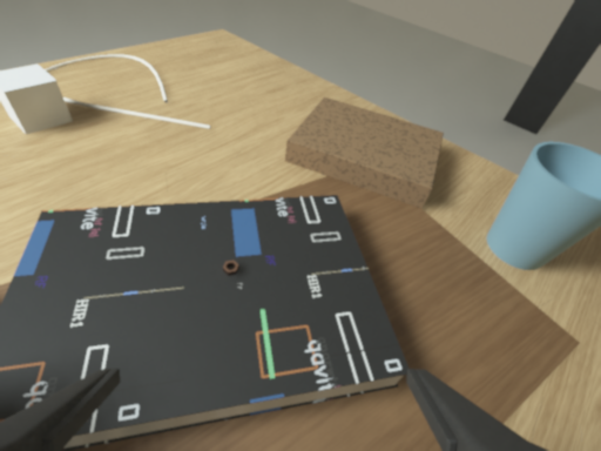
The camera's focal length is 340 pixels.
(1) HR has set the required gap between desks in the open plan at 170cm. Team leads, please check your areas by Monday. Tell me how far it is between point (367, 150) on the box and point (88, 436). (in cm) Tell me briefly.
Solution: Straight line: 32.8 cm.
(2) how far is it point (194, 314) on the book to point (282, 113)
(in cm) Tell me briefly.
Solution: ~32.6 cm
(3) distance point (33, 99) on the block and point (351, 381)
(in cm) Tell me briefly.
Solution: approx 41.3 cm
